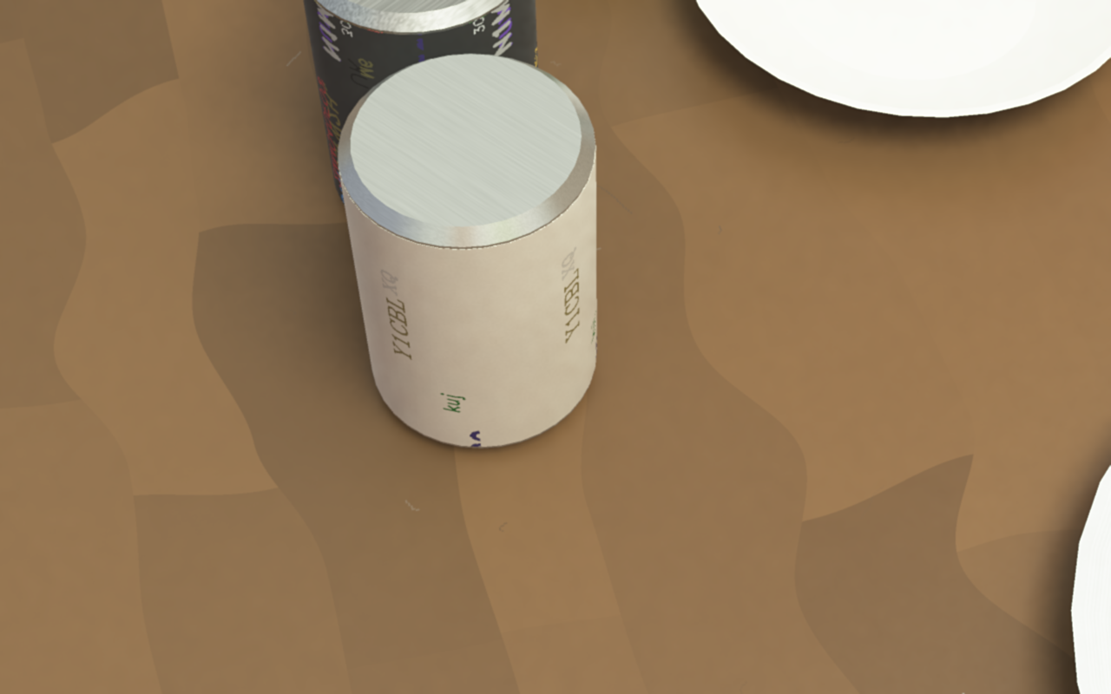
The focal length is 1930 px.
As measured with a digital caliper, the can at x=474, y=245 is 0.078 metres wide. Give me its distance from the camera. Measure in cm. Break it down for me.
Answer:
True size ≈ 7.8 cm, as given
Edges: (352, 251), (595, 251)
Size in the image = 595 − 352 = 243 px
Depth = focal length × true size / size in the image = 1930 × 7.8 / 243 = 62.0 cm
